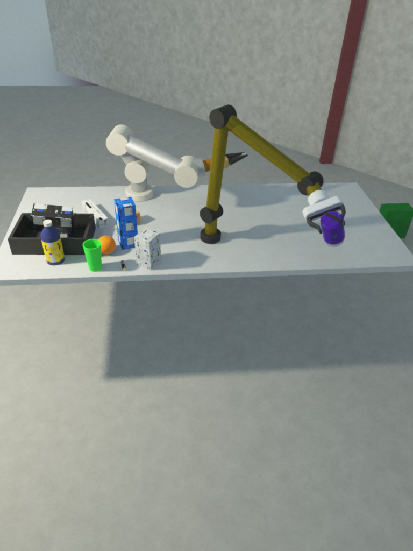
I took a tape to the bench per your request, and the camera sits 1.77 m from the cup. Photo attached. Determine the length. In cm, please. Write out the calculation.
Distance from the camera = 177.0 cm (from the question)
Endpoints: (91, 239), (93, 271)
Span in pixels = √((93 - 91)² + (271 - 239)²) = 32 px
Focal length ≈ 450 px
True span = distance from the camera × span in pixels / focal length = 177.0 × 32 / 450 = 12.6 cm
